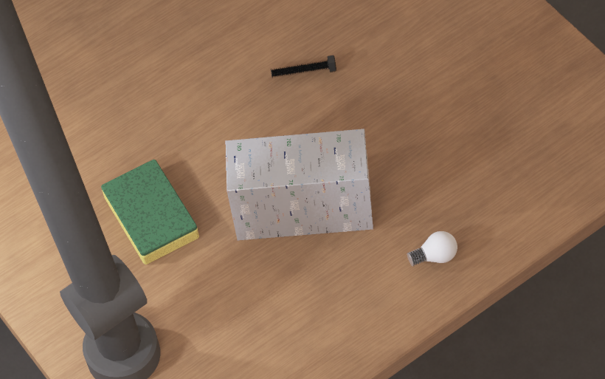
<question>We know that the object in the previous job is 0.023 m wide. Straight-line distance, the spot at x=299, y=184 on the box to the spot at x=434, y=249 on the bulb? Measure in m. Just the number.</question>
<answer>0.17</answer>
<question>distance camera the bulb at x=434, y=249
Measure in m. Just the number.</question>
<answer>2.05</answer>
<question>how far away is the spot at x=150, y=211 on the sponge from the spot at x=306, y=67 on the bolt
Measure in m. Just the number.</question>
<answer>0.27</answer>
